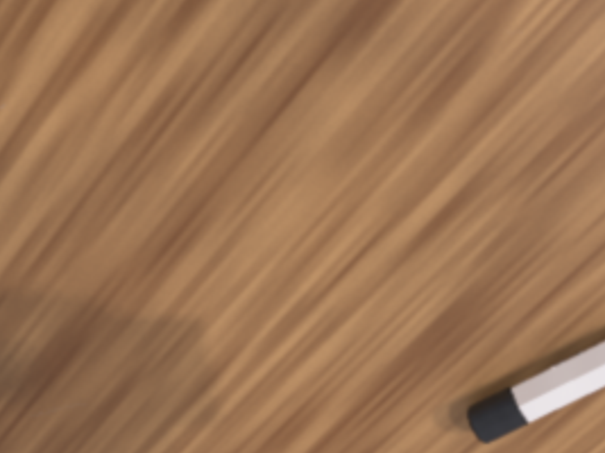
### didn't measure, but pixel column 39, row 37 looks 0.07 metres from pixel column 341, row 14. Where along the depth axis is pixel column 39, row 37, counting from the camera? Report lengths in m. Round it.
0.18 metres

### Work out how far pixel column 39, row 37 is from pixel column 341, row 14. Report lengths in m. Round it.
0.06 metres

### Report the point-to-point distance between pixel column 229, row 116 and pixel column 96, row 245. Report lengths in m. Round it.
0.04 metres

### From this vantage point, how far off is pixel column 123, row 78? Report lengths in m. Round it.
0.19 metres

